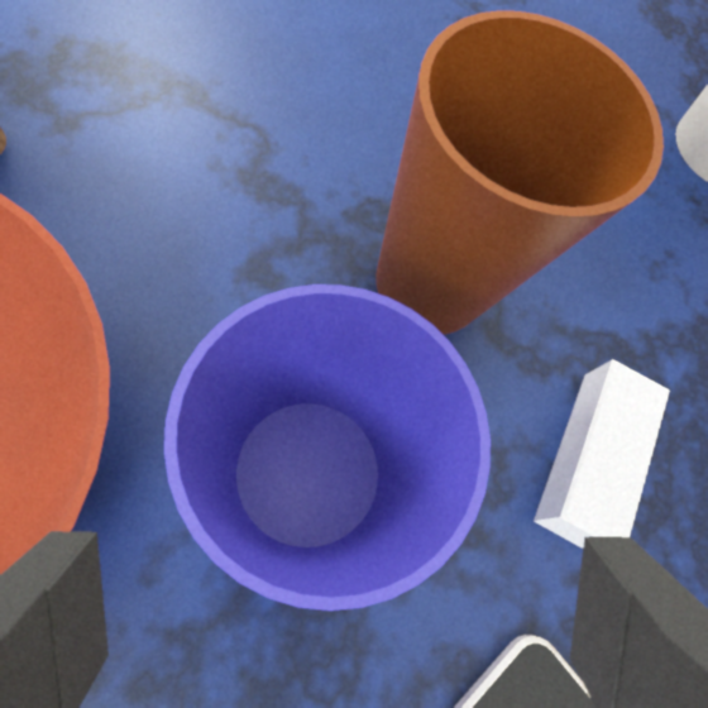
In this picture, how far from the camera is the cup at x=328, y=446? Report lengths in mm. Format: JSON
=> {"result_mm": 230}
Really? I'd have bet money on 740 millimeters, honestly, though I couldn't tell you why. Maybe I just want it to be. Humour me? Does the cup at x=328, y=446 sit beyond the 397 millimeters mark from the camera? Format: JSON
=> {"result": false}
